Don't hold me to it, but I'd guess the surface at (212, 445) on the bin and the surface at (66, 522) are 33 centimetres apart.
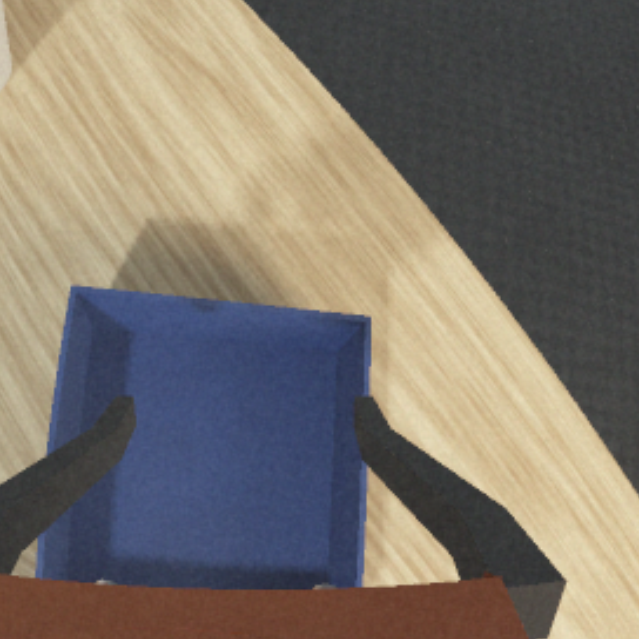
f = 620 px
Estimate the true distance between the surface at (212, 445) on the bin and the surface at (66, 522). ~7.4 centimetres
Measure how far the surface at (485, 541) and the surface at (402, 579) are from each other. ~17.9 centimetres
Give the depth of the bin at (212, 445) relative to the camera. ~27 centimetres
